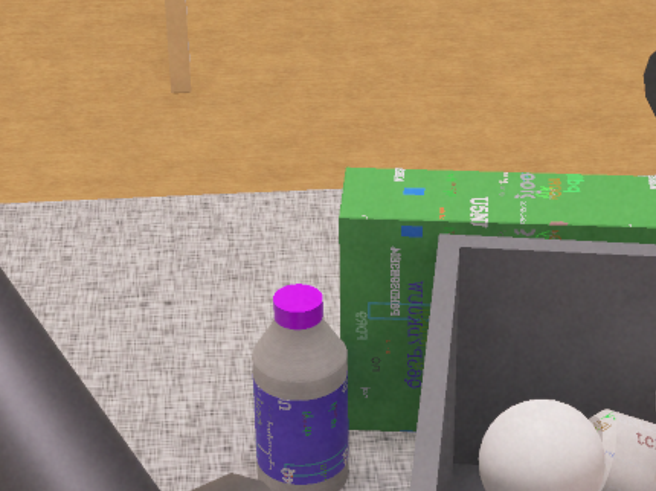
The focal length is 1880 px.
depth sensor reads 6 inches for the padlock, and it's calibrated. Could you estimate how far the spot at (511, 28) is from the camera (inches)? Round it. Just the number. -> 137
